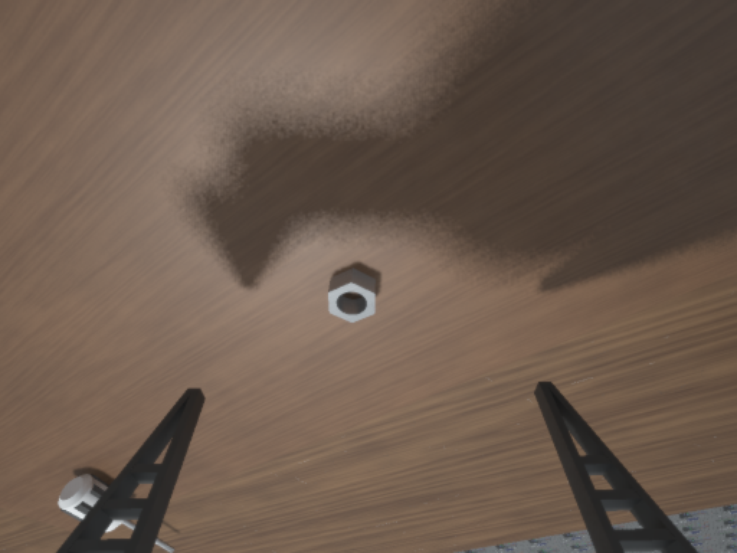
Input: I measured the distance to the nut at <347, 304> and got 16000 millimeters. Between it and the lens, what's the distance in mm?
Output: About 140 millimeters, going by the photo. Is 16000 millimeters a typo?
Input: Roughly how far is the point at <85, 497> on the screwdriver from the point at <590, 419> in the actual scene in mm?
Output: 278 millimeters
